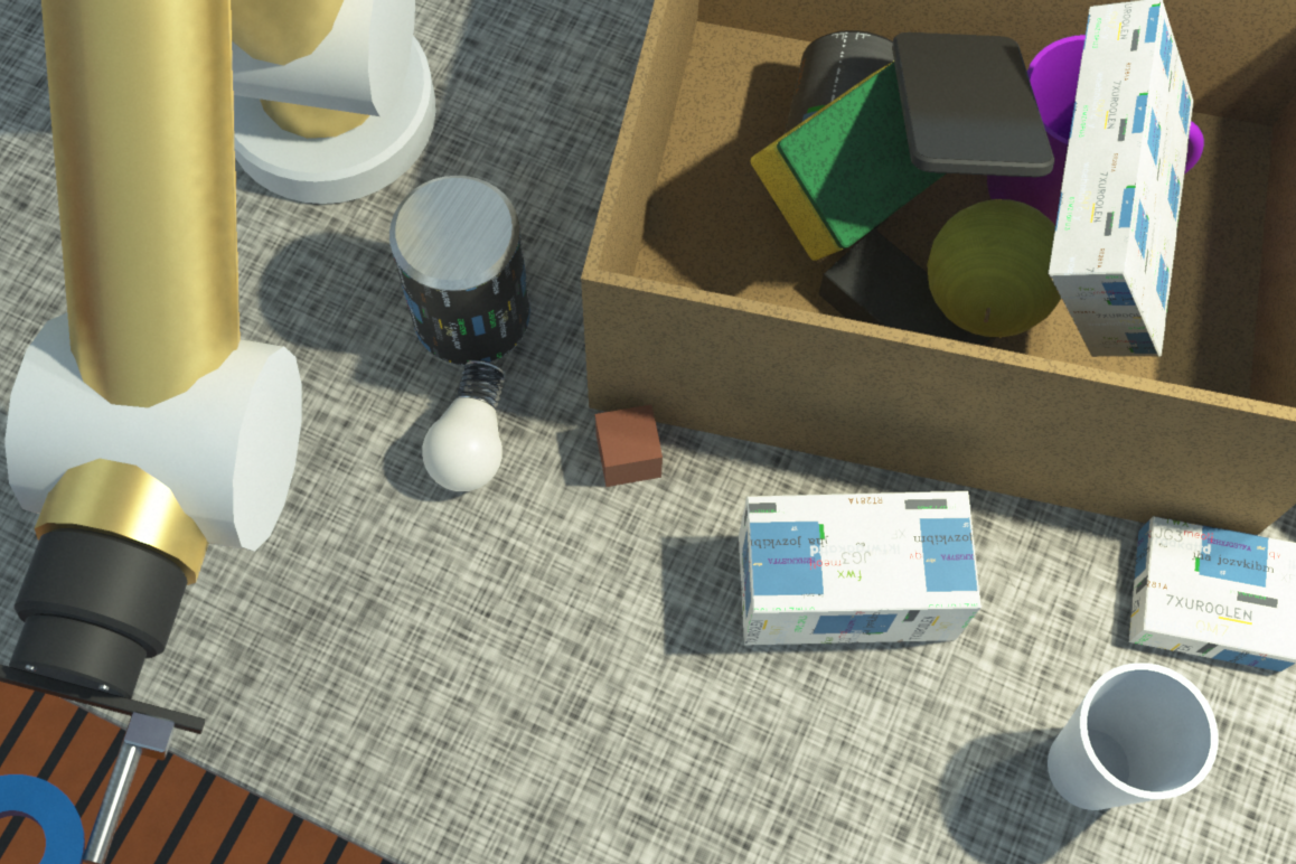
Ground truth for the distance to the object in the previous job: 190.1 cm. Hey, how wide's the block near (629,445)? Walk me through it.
Depth ≈ 90.8 cm
Opposite edges: (598, 451), (658, 440)
Apparent span = √((658 - 598)² + (451 - 440)²) = 61 px
Focal length ≈ 1550 px
Actual span = depth · apparent span / focal length = 90.8 · 61 / 1550 = 3.6 cm
